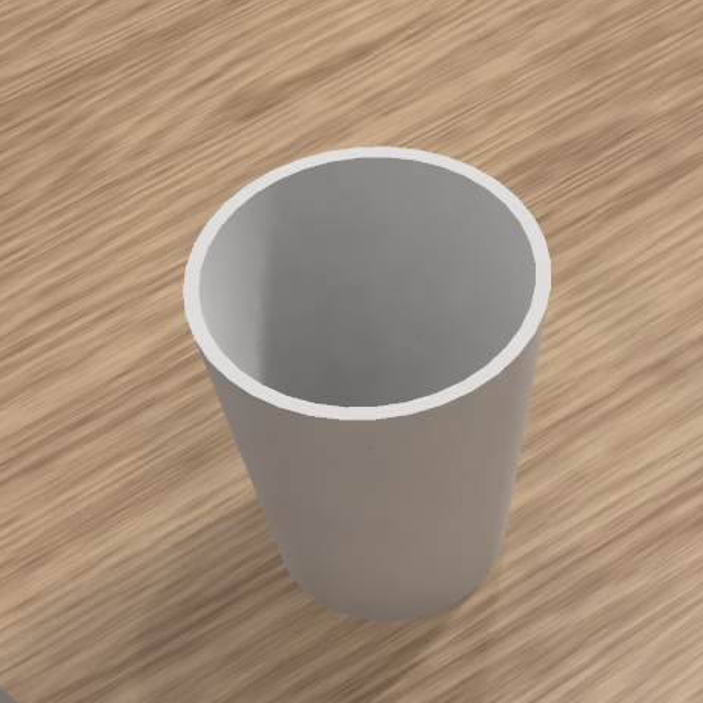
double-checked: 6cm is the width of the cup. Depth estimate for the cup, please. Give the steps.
Actual size: about 6.0 cm (as stated)
Endpoints: (199, 348), (526, 409)
Size in pixels = sqrt((526 - 199)^2 + (409 - 348)^2) = 333 px
Focal length: about 2430 px
Distance = focal length * actual size / size in pixels = 2430 * 6.0 / 333 = 43.8 cm
